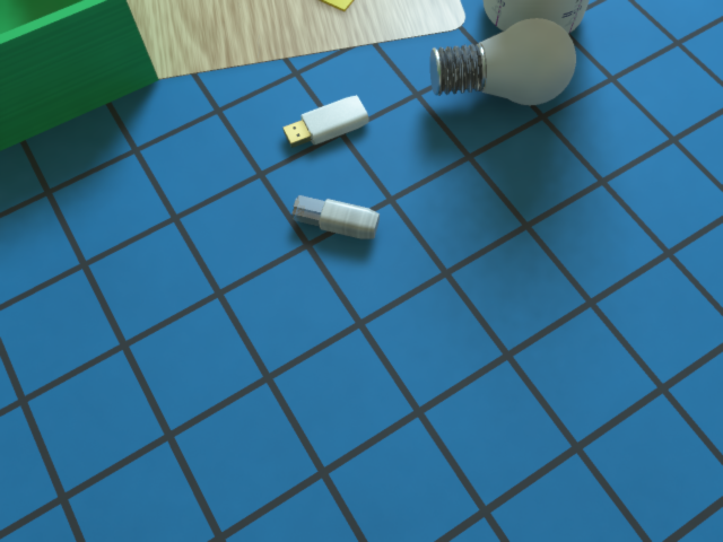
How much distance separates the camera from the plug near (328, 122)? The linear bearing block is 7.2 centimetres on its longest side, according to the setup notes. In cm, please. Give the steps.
Real span ≈ 4.6 cm
Opposite edges: (287, 137), (364, 108)
Span in pixels = √((364 − 287)² + (137 − 108)²) = 82 px
Focal length ≈ 680 px
Distance from the camera = focal length × real span / span in pixels = 680 × 4.6 / 82 = 38.1 cm
